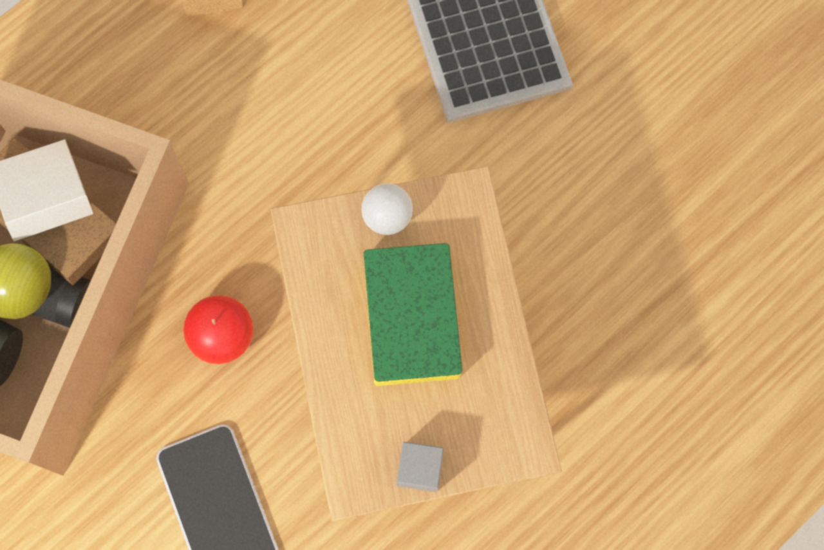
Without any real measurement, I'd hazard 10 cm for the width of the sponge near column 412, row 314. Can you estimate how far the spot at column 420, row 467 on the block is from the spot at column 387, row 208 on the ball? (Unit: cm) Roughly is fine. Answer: 21 cm
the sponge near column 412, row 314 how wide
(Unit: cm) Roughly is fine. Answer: 7 cm
